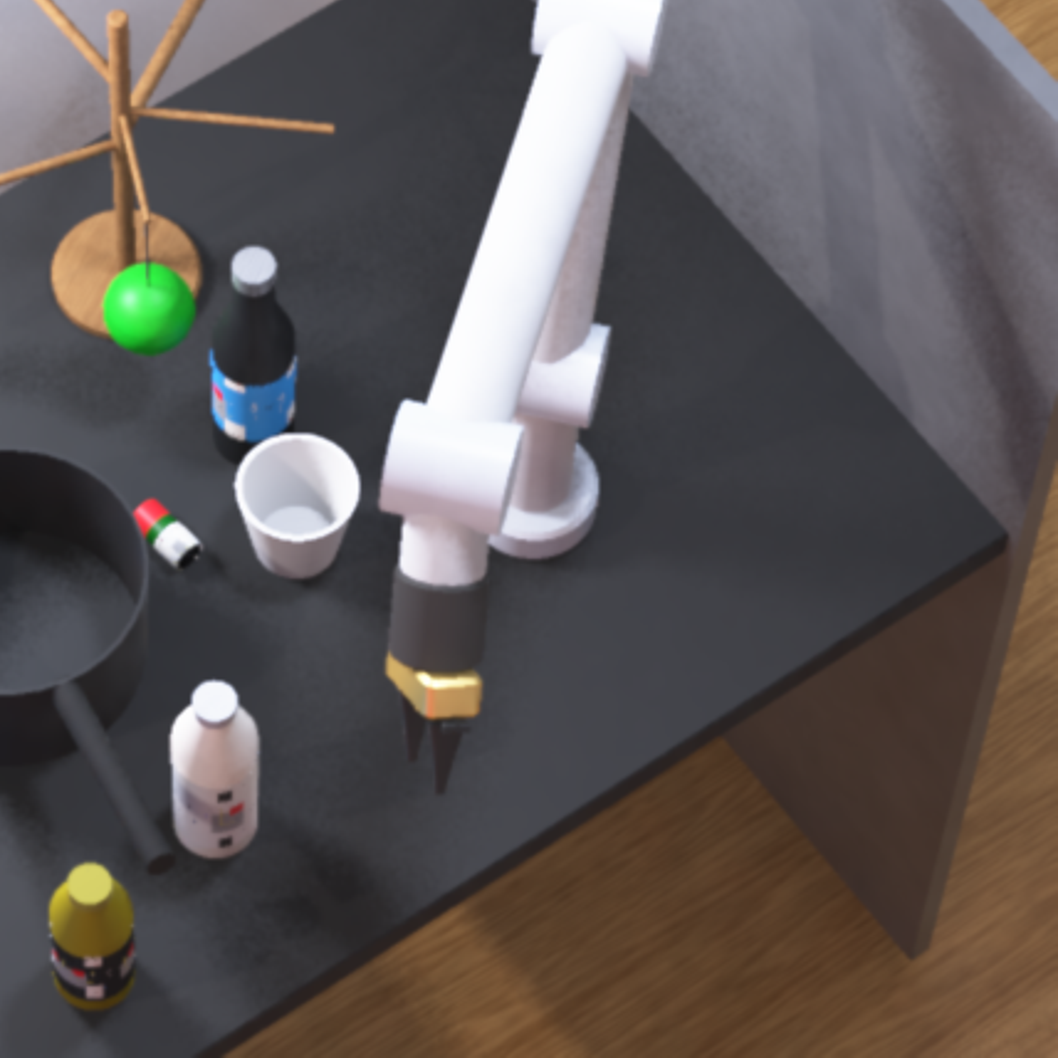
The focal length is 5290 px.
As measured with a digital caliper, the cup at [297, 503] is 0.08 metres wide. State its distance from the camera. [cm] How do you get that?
Actual span ≈ 8.0 cm (your figure)
Endpoints: (241, 506), (352, 506)
Span in pixels = 352 - 241 = 111 px
Distance from the camera = focal length · actual span / span in pixels = 5290 · 8.0 / 111 = 381.3 cm
